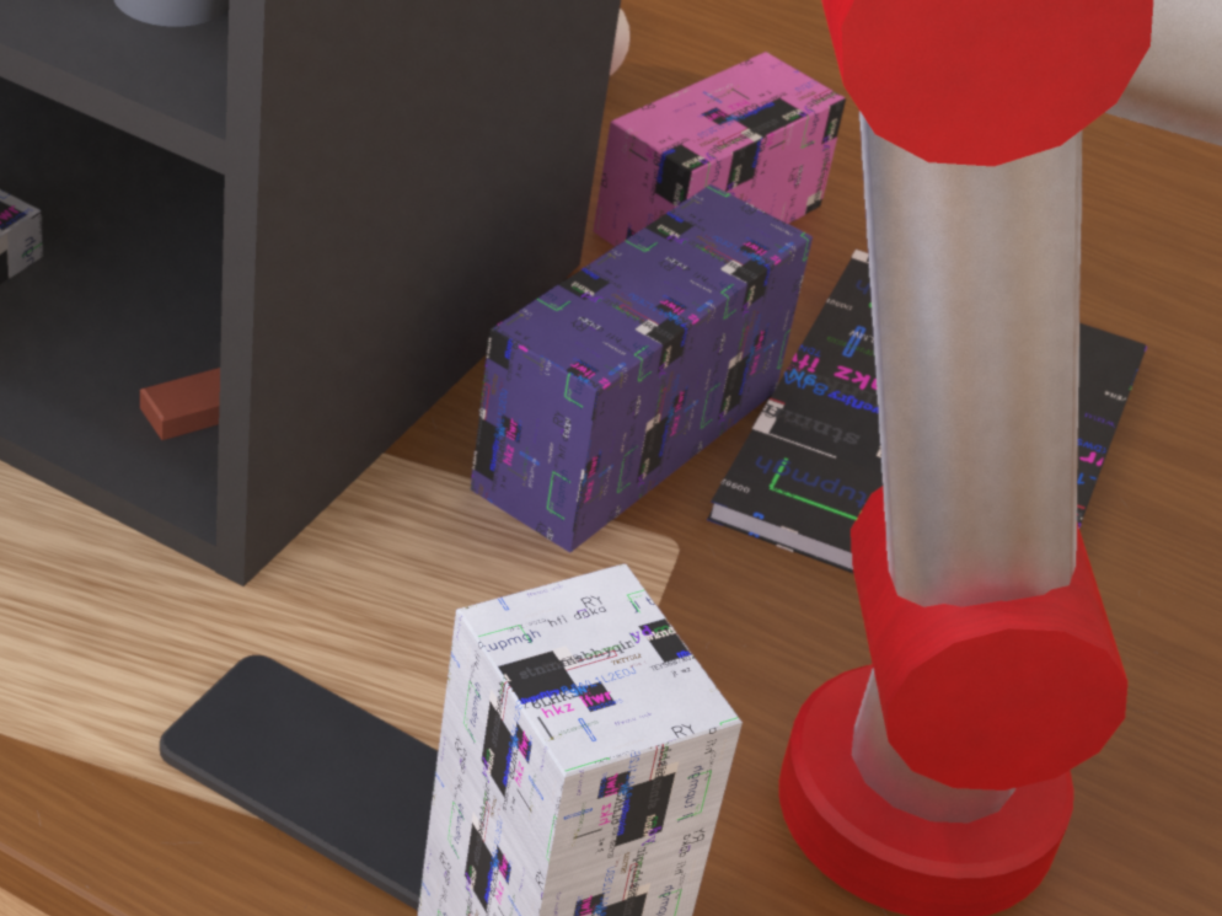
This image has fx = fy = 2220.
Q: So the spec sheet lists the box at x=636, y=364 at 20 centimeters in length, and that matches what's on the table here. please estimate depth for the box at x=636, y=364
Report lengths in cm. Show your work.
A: Physical span = 20.0 cm (your figure)
Edge pixels: (471, 487), (799, 230)
Span in pixels = √((799 − 471)² + (487 − 230)²) = 417 px
Depth = focal length × physical span / span in pixels = 2220 × 20.0 / 417 = 106.5 cm
